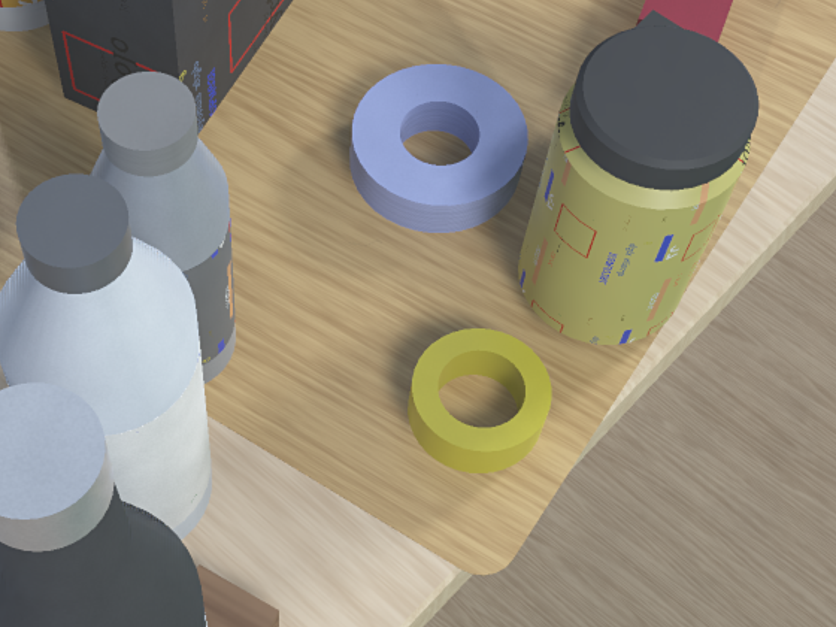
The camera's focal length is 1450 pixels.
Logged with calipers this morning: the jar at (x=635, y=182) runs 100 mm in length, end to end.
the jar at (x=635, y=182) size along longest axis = 100 mm
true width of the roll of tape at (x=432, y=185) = 57 mm
